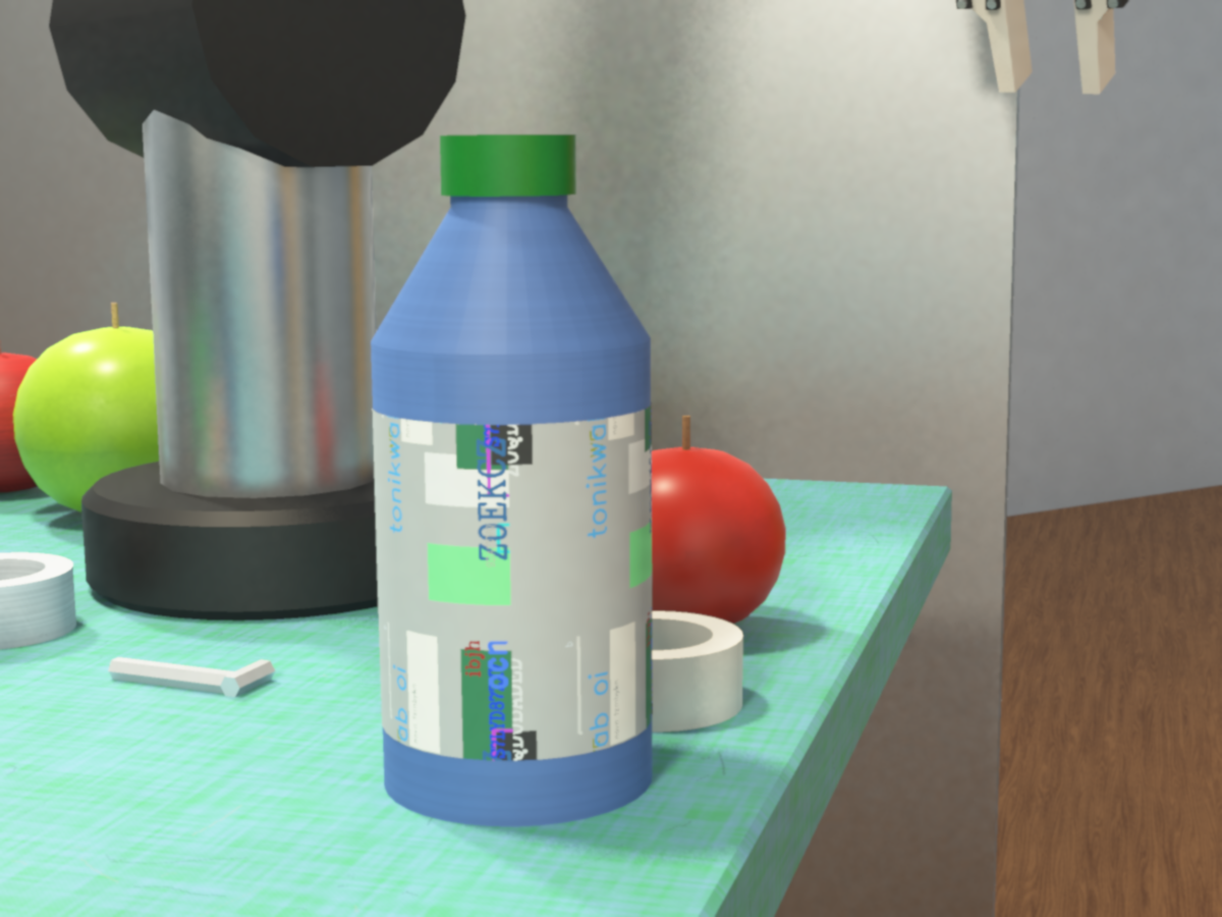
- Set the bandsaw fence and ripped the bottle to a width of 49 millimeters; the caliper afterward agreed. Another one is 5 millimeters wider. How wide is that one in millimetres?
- Going by the figure you gave, it's 54 millimeters.
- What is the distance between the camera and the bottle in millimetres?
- Depth: 304 millimeters.
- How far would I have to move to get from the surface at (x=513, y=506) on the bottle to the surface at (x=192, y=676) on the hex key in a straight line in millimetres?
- Straight line: 124 millimeters.
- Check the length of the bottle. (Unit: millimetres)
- 120 millimeters end to end.
